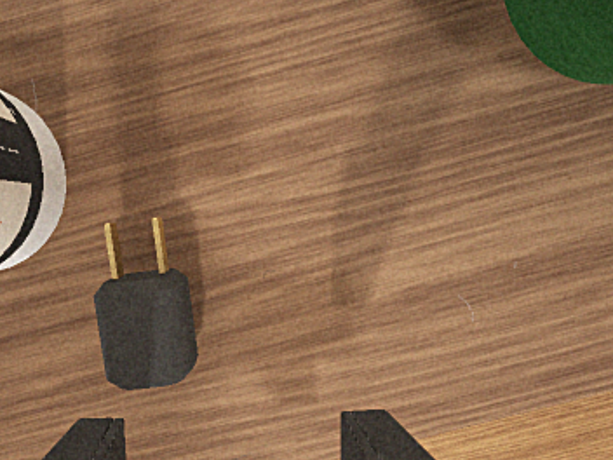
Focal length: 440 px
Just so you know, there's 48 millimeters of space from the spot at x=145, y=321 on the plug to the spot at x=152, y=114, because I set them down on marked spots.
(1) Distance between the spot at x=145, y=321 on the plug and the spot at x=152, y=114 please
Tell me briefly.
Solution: No need to estimate: it's 48 millimeters.
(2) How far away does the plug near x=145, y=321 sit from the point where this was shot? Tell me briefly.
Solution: The depth is 81 millimeters.
